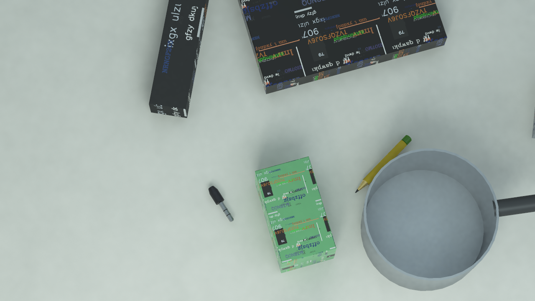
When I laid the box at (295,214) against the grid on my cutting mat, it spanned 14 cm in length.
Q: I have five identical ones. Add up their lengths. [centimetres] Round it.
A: 70 cm
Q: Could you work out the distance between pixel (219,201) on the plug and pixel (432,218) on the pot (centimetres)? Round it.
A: ~29 cm
